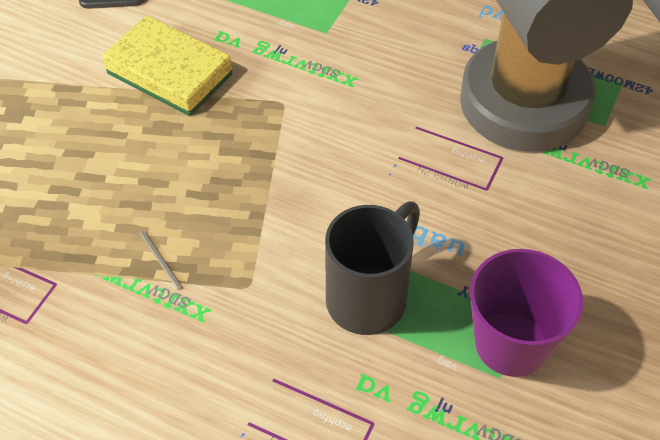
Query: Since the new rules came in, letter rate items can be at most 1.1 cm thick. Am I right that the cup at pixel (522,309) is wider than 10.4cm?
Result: Nope
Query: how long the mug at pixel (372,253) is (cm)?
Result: 10.9
